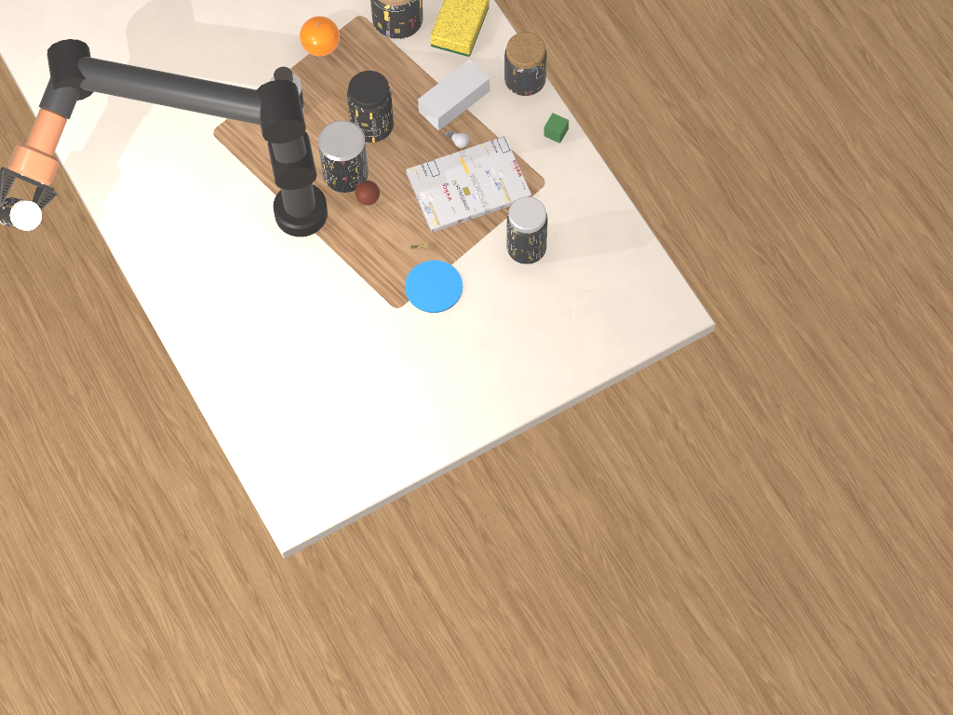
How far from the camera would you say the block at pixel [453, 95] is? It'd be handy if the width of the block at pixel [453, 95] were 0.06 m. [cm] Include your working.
Actual span: about 6.1 cm
Edge pixels: (442, 80), (465, 109)
Span in pixels = sqrt((465 - 442)^2 + (109 - 80)^2) = 37 px
Focal length: about 2250 px
Depth = focal length * actual span / span in pixels = 2250 * 6.1 / 37 = 370.9 cm
